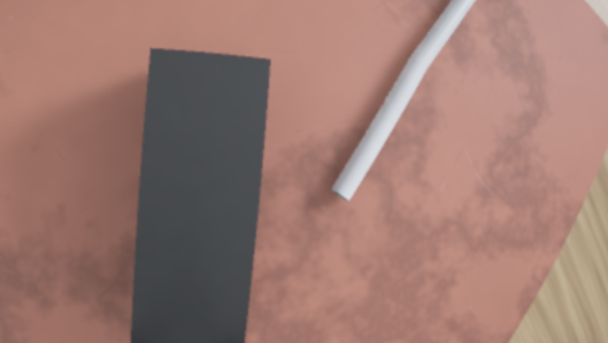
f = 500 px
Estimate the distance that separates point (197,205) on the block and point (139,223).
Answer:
16 mm
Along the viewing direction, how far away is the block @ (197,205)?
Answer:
124 mm
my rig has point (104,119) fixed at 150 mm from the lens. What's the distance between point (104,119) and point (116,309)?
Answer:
64 mm
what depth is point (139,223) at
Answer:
124 mm
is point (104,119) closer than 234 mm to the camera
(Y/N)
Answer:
Y
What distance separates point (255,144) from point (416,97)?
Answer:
74 mm
